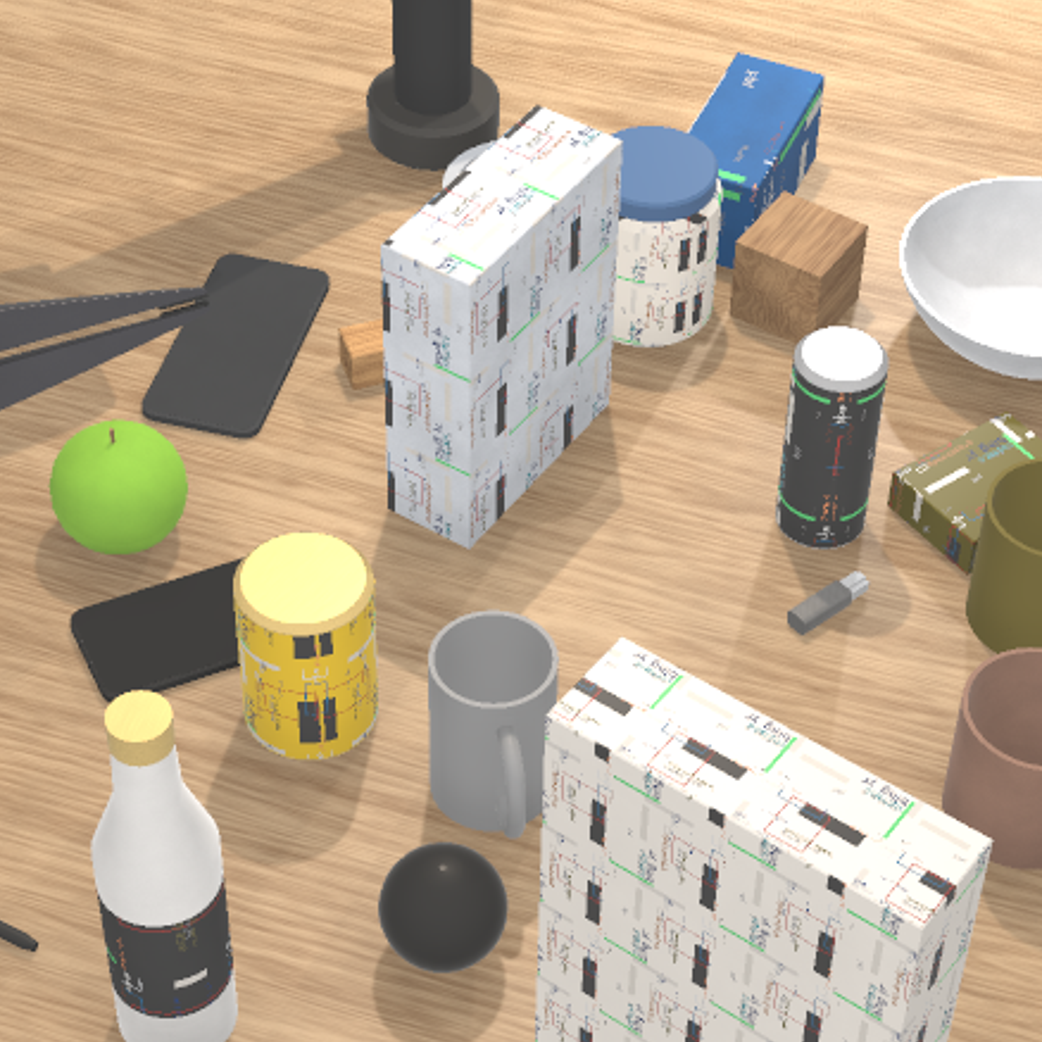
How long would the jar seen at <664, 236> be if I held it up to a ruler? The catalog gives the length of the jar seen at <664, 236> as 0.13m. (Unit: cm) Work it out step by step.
Physical span: about 13.0 cm, as given
Answer: 13.0 cm
